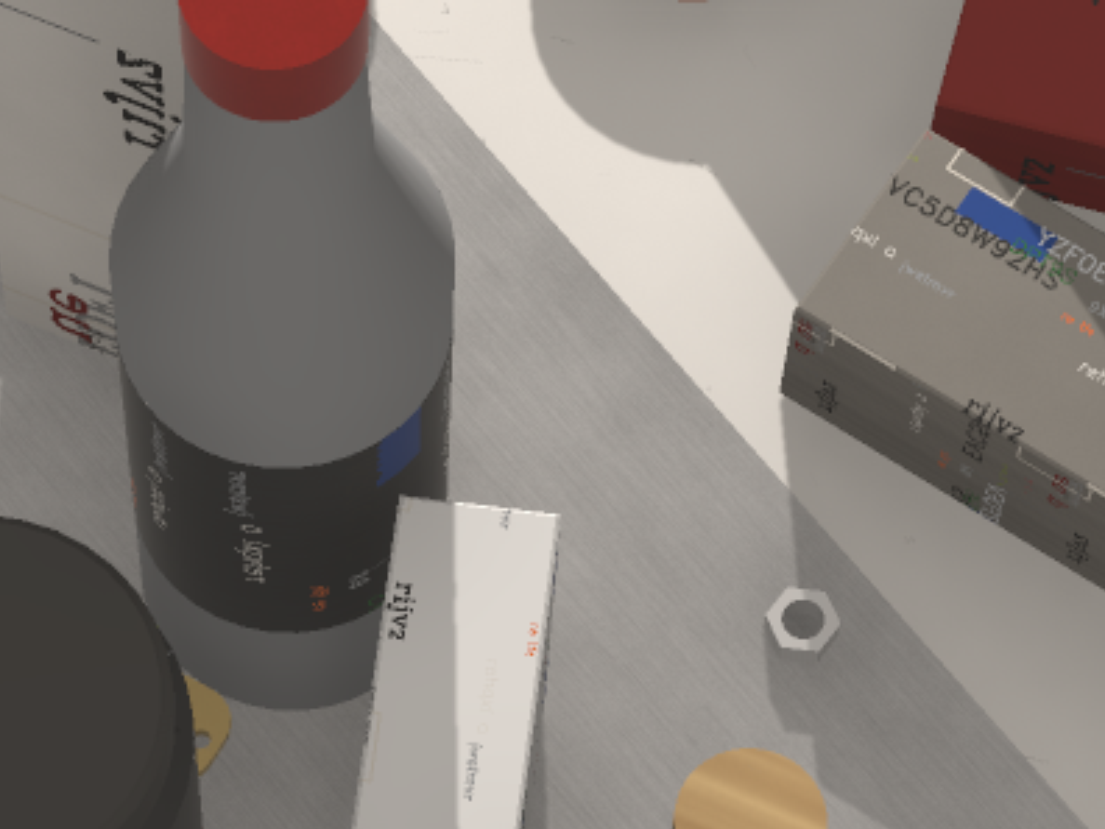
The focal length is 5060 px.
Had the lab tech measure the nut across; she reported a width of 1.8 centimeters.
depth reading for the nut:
126.5 centimeters
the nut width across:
1.8 centimeters
